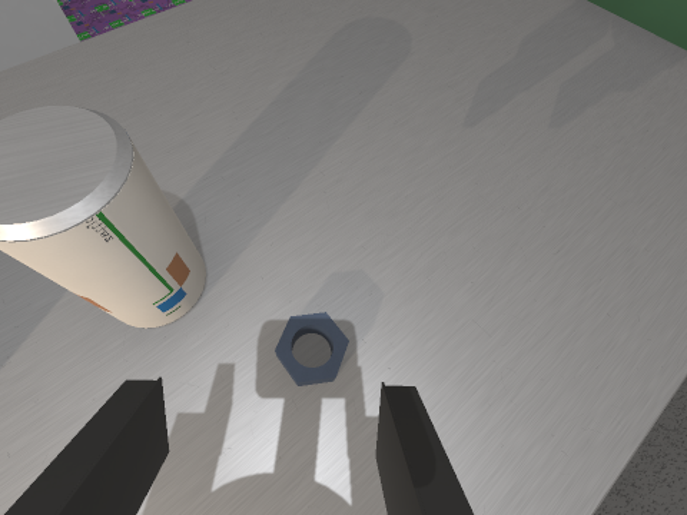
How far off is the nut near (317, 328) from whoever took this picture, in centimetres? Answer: 21.1 cm.
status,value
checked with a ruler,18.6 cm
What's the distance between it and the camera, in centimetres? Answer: 18.6 cm.
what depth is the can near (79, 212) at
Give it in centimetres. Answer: 9.9 cm.
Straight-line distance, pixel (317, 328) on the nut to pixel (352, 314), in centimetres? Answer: 2.8 cm.
